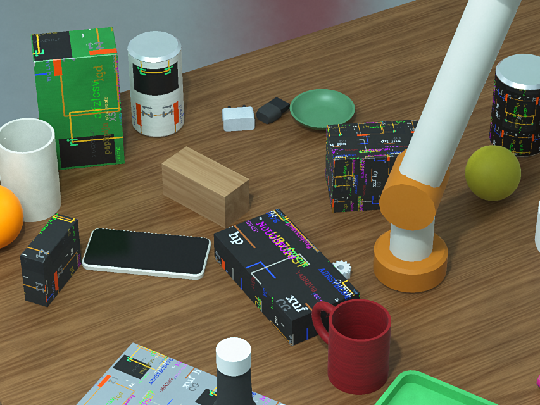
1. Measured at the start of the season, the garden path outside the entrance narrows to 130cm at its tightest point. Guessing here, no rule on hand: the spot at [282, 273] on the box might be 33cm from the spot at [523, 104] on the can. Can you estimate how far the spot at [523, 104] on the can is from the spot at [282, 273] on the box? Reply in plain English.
The direct distance between the spot at [282, 273] on the box and the spot at [523, 104] on the can works out to 39cm.
